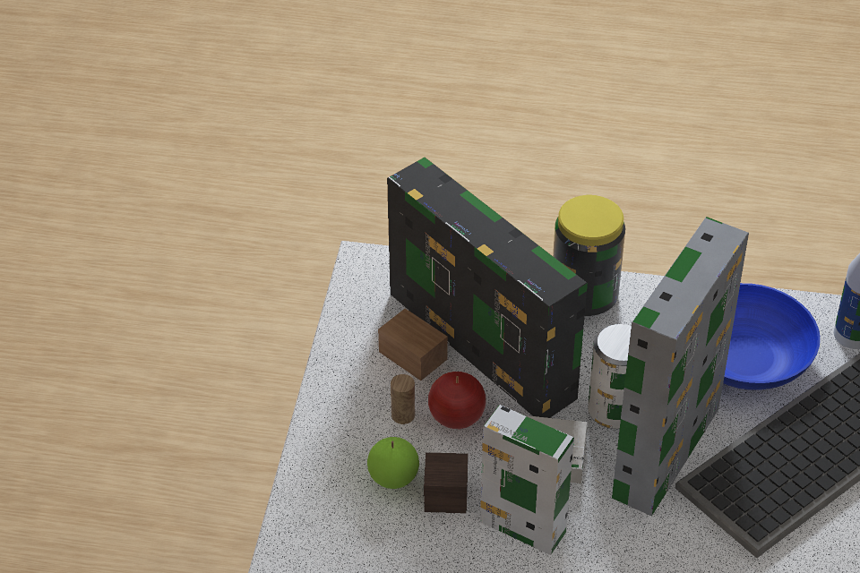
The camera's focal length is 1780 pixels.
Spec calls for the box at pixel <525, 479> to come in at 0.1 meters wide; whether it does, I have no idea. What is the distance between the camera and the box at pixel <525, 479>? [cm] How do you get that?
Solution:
Real size ≈ 10.0 cm
Edge pixels: (482, 476), (569, 483)
Apparent size = √((569 − 482)² + (483 − 476)²) = 87 px
Distance = focal length × real size ÷ apparent size = 1780 × 10.0 ÷ 87 = 204.6 cm
